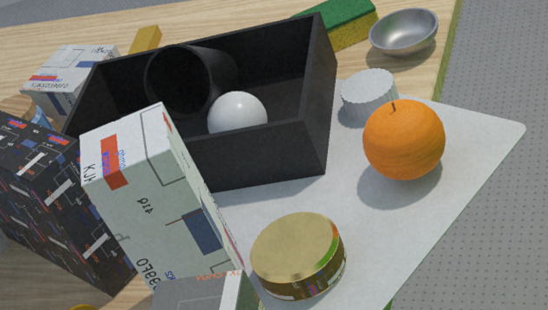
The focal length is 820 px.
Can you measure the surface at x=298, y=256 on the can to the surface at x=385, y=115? 16 centimetres
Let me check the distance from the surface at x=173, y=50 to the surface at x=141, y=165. 29.7 centimetres
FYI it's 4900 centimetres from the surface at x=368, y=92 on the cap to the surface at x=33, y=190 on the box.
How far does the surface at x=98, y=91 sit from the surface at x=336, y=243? 43.9 centimetres
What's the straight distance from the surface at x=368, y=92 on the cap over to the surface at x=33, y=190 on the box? I think there's been a mix-up: it looks like 36.5 centimetres, not 4900 centimetres.
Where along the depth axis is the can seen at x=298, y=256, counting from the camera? 72.6 centimetres
